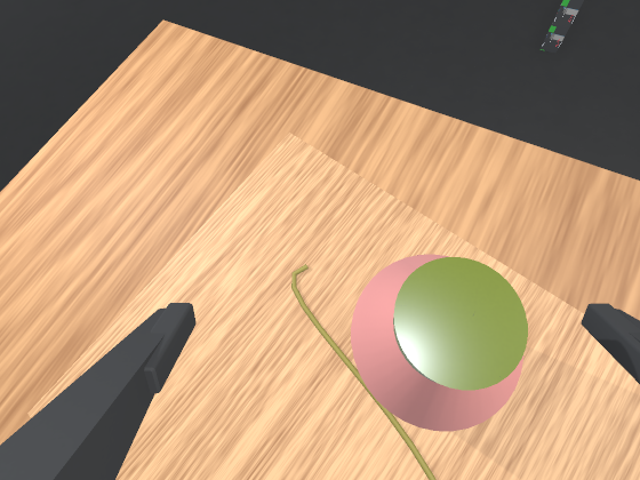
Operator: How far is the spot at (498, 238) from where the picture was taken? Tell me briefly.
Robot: The camera is 0.237 meters from the spot at (498, 238).
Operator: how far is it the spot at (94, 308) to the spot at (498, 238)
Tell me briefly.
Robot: I'd say 0.309 meters.
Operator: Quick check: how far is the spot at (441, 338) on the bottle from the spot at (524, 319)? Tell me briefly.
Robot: The distance is about 0.019 meters.
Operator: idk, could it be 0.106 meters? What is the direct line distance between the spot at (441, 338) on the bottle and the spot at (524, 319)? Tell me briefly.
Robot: approx 0.019 meters
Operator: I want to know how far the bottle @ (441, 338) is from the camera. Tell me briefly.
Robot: Close to 0.078 meters.
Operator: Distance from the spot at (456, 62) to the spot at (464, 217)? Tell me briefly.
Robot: It comes to 1.02 meters.
